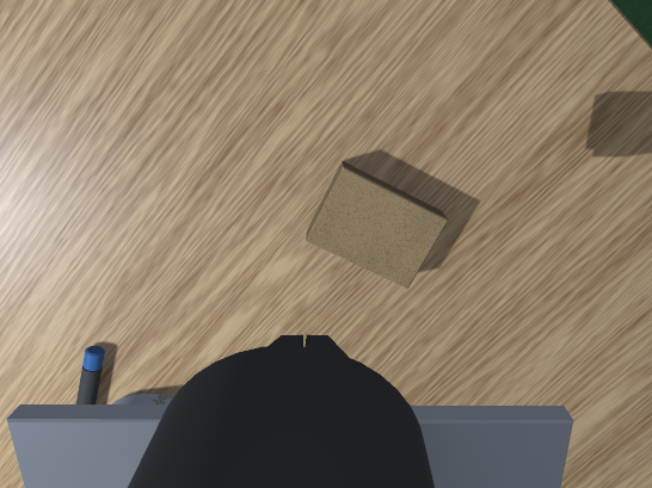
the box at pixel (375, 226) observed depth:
0.276 metres
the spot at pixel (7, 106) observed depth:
0.279 metres
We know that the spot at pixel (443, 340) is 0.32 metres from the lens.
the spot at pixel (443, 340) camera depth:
0.32 metres
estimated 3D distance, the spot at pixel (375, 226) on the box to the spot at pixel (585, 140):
0.126 metres
